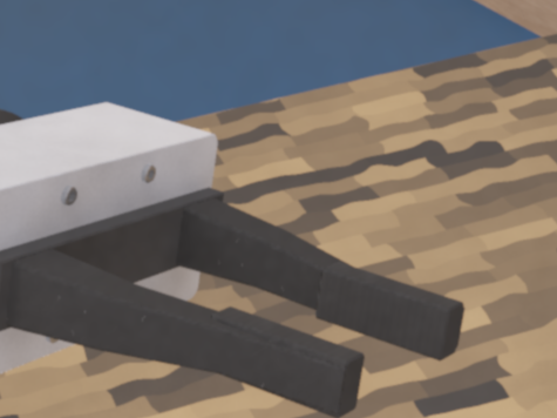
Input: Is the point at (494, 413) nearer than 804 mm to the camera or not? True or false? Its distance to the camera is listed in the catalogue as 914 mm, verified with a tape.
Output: False
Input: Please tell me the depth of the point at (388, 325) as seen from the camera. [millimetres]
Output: 529
